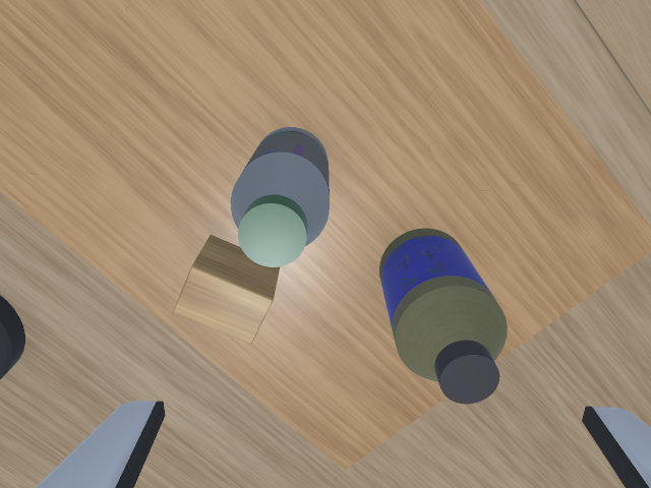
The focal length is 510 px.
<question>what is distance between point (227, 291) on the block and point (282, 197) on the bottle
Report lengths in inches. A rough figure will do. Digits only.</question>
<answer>5</answer>
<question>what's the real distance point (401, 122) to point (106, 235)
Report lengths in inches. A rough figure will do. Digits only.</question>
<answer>9</answer>
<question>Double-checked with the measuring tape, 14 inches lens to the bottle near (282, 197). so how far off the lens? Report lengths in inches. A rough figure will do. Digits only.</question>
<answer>14</answer>
